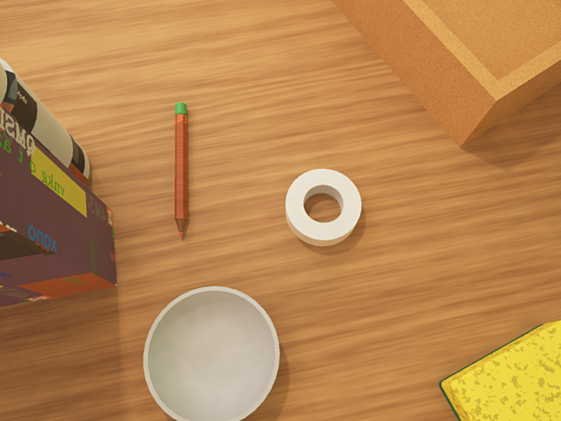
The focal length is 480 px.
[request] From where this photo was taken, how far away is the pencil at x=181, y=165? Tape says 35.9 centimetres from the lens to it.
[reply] 35.9 centimetres.
